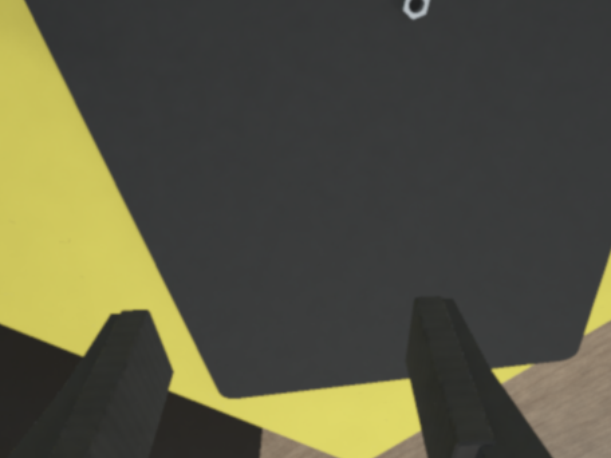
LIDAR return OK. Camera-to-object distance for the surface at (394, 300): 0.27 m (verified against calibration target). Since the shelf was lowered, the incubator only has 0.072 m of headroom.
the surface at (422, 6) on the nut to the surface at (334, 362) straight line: 0.239 m
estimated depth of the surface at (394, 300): 0.27 m
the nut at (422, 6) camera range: 0.168 m
